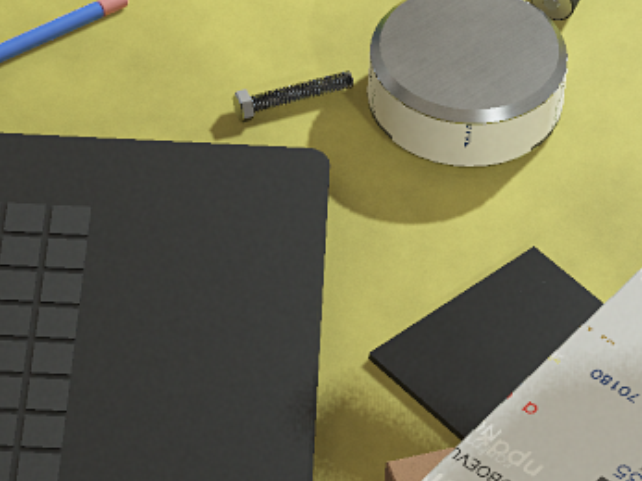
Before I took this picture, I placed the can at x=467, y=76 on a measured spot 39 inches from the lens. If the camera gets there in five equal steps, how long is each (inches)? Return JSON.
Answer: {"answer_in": 7.8}
